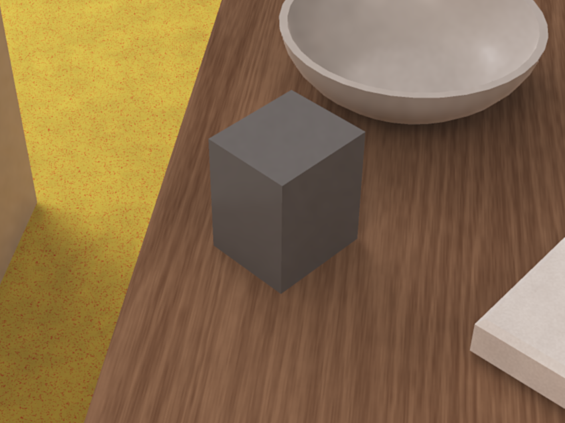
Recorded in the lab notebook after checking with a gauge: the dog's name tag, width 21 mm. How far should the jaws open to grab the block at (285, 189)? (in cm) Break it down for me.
Distance ~ 32.5 cm
Opposite edges: (210, 186), (360, 197)
Apparent span = sqrt((360 - 210)**2 + (197 - 186)**2) = 150 px
Focal length ~ 1060 px
Physical span = distance * apparent span / focal length = 32.5 * 150 / 1060 = 4.6 cm
